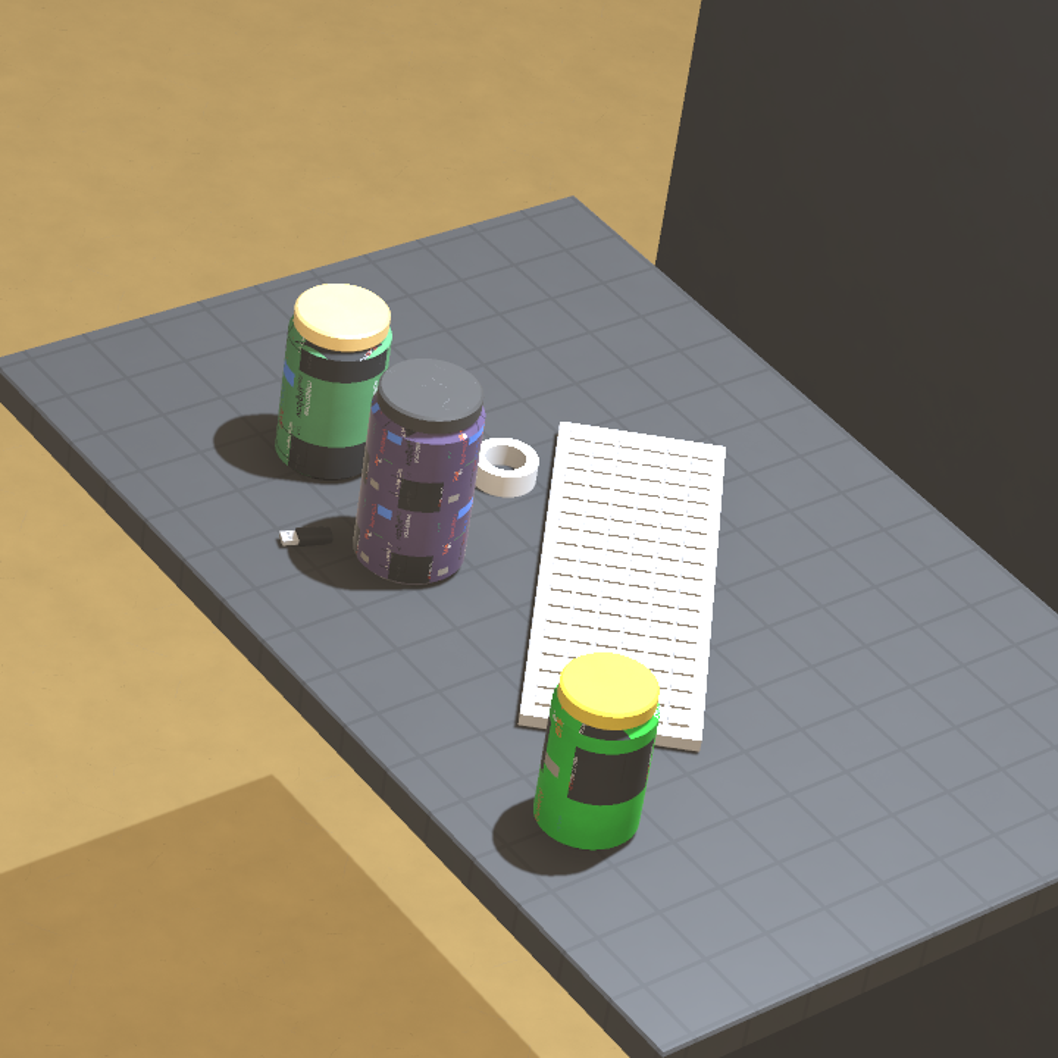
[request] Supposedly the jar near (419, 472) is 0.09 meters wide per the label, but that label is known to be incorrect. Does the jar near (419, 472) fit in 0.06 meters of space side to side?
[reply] nope
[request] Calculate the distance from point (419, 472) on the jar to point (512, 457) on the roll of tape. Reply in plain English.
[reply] Going straight from point (419, 472) on the jar to point (512, 457) on the roll of tape covers 0.21 meters.
